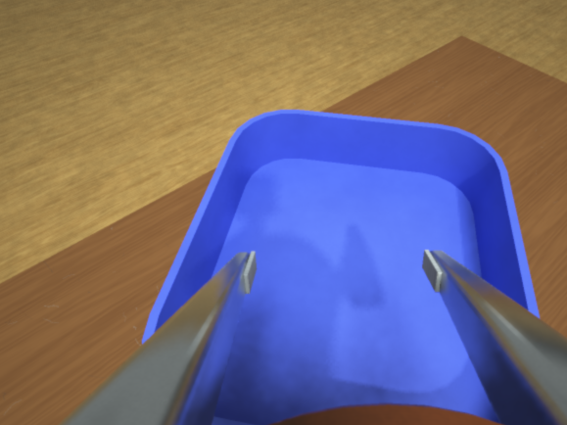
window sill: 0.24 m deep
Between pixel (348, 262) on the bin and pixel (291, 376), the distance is 0.094 m.
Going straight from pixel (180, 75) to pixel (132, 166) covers 0.602 m.
